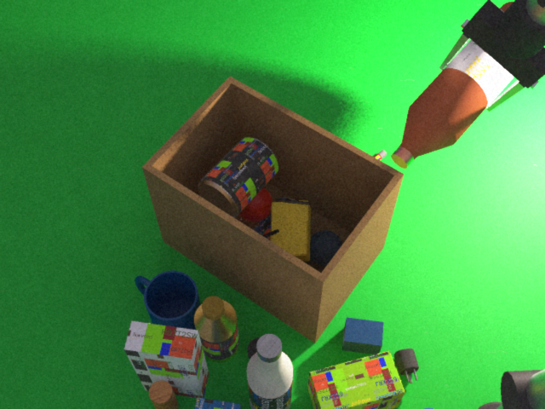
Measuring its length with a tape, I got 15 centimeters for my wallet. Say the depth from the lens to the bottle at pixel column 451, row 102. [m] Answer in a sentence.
The camera is 1.051 m from the bottle at pixel column 451, row 102.
